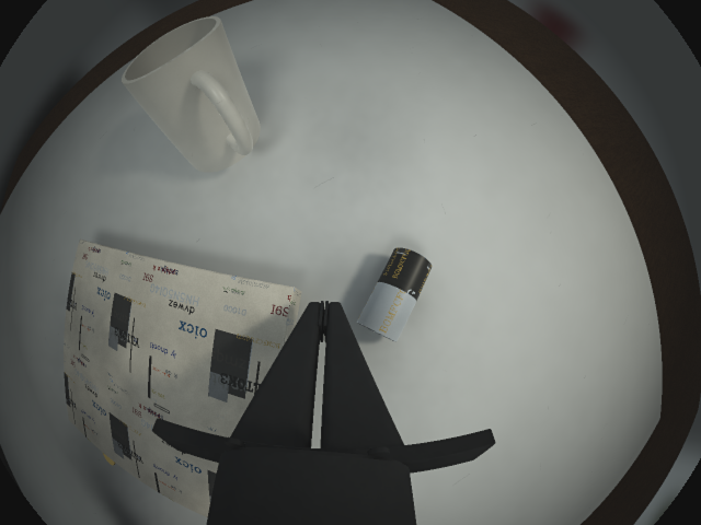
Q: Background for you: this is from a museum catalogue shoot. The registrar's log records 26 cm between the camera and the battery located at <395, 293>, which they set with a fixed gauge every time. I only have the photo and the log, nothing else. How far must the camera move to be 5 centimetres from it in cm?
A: 21
